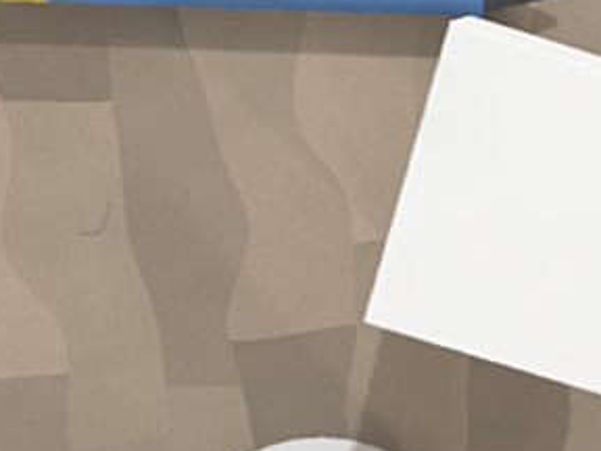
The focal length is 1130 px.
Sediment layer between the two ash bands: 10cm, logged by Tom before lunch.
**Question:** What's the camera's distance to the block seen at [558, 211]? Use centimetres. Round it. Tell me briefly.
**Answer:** About 15cm.

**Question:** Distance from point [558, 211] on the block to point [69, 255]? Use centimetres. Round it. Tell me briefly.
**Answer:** roughly 10cm

